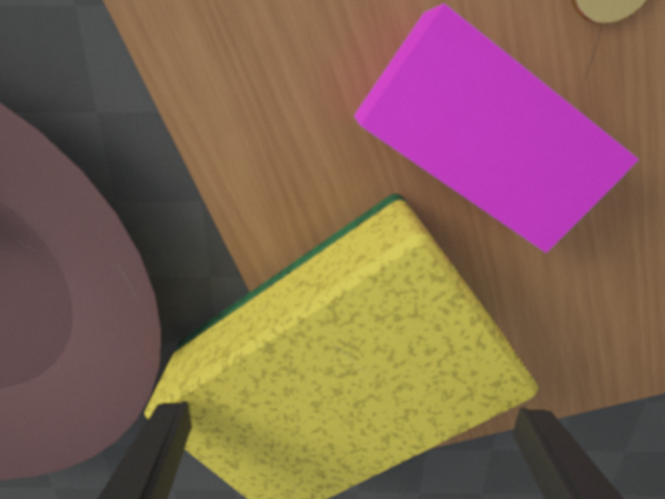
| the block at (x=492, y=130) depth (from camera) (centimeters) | 10 |
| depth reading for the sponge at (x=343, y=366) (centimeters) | 11 |
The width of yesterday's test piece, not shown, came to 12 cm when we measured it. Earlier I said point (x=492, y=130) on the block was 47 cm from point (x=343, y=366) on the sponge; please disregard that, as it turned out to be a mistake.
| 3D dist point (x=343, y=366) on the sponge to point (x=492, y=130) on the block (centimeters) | 7 |
